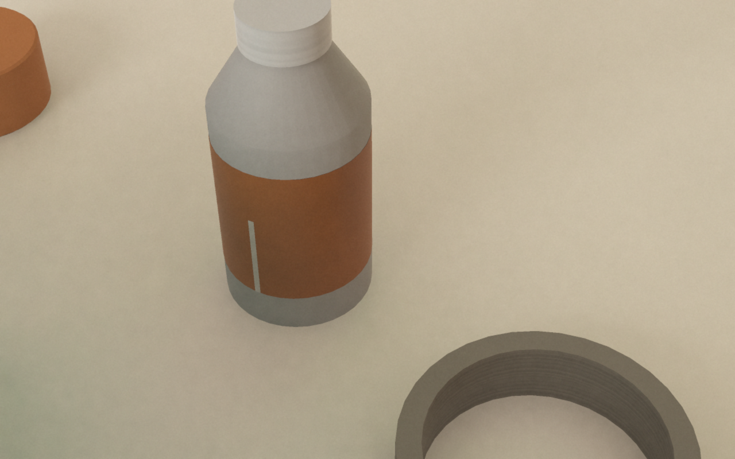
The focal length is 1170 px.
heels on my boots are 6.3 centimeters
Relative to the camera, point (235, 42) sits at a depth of 54.9 centimeters.
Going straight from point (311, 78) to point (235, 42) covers 19.9 centimeters.
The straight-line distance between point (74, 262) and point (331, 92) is 14 centimeters.
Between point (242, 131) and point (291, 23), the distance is 3.8 centimeters.
